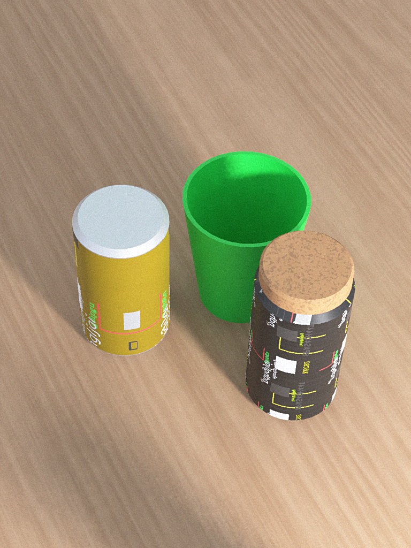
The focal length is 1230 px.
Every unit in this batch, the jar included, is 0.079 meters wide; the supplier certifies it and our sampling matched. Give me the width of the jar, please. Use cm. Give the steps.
Real span ≈ 7.9 cm (your figure)
Answer: 7.9 cm
